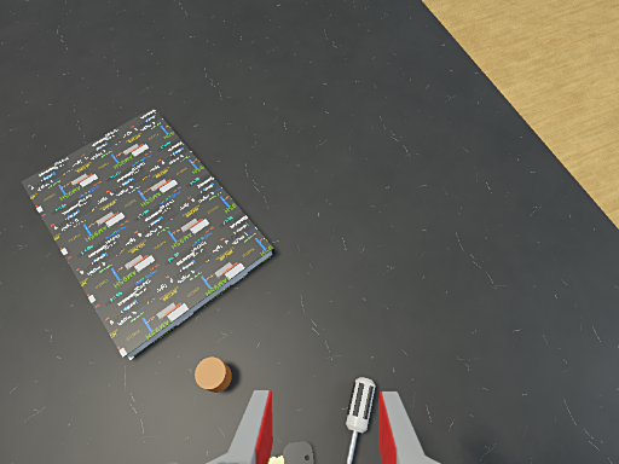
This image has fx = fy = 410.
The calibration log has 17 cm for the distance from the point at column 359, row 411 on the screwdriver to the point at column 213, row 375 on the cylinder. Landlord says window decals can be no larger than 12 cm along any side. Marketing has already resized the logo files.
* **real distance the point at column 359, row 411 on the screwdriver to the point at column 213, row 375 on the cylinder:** 17 cm
